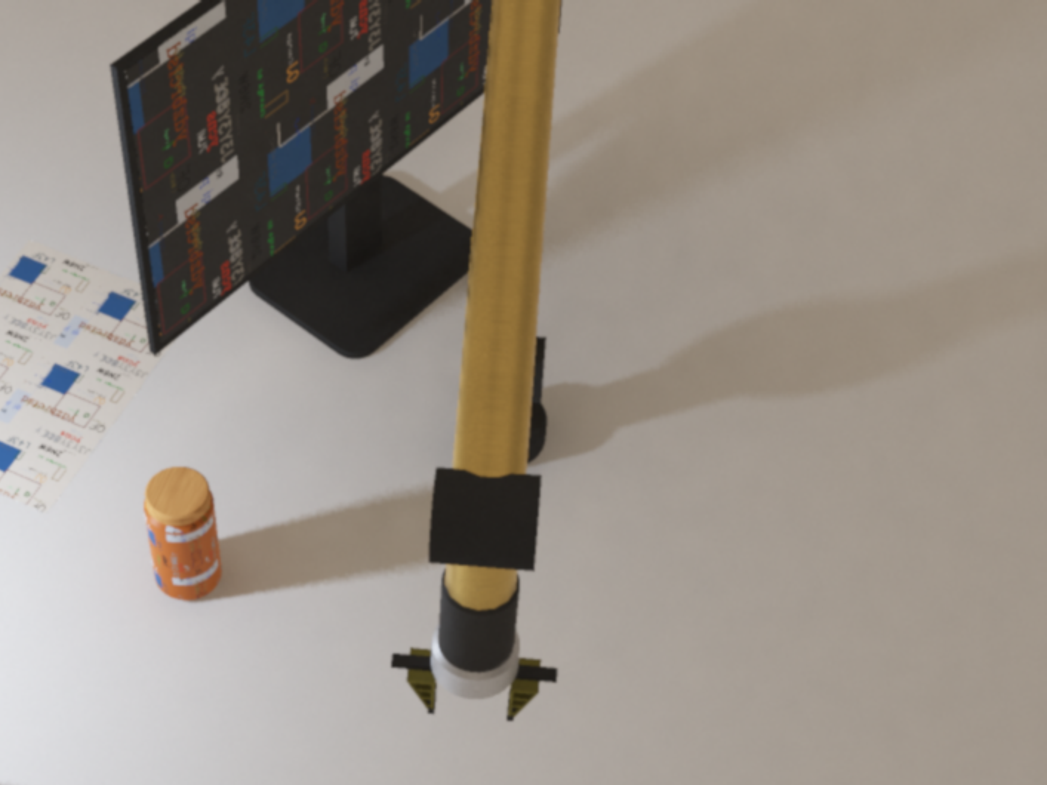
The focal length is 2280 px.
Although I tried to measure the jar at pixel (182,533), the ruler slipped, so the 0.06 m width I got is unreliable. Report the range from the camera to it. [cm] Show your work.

Actual span ~ 6.2 cm
Edge pixels: (148, 537), (216, 529)
Span in pixels = sqrt((216 - 148)**2 + (537 - 529)**2) = 68 px
Depth = focal length * actual span / span in pixels = 2280 * 6.2 / 68 = 207.9 cm
